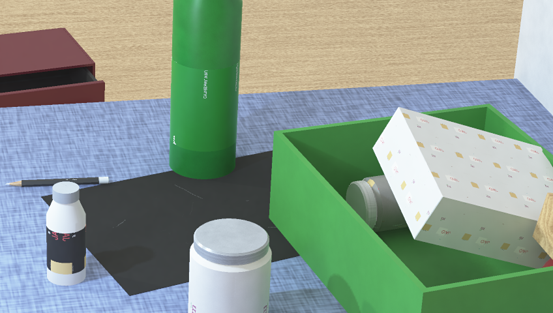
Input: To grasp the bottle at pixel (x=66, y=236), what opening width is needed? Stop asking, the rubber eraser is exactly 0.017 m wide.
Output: approximately 0.04 m
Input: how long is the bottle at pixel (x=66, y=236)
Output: approximately 0.12 m
